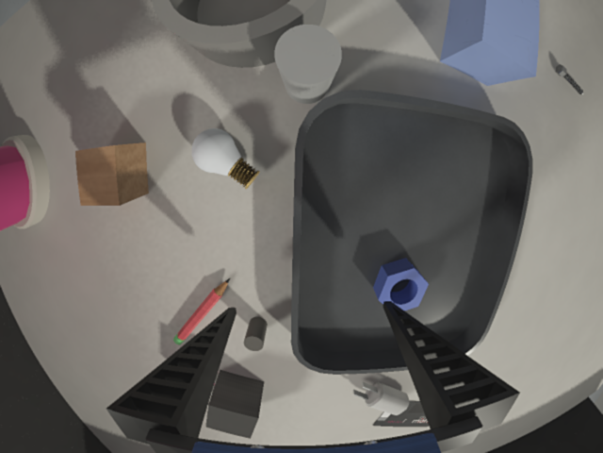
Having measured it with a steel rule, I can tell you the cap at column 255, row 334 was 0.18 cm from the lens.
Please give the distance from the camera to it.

I think there's been a mix-up: it looks like 0.184m, not 0.18 cm.

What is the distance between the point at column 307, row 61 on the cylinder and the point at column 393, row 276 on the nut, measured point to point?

I get 0.135m.

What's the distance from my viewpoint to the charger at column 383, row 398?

The camera is 0.209m from the charger at column 383, row 398.

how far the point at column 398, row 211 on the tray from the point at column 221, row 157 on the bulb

Close to 0.116m.

